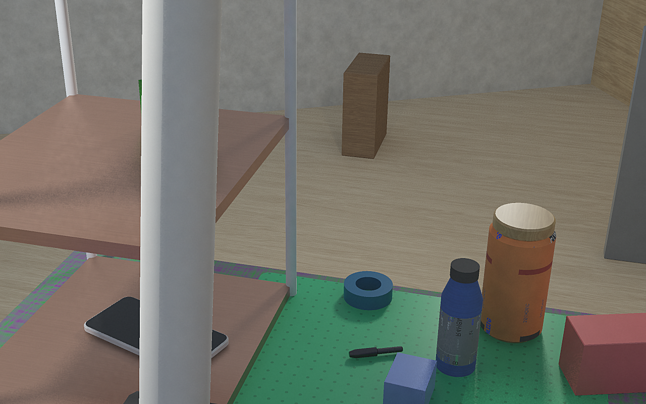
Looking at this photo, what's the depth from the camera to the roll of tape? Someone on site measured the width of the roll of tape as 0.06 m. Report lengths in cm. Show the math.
True size ≈ 6.0 cm, as given
Opposite edges: (343, 290), (392, 290)
Size in the image = 392 − 343 = 49 px
Focal length ≈ 870 px
Depth = focal length × true size ÷ size in the image = 870 × 6.0 ÷ 49 = 106.5 cm
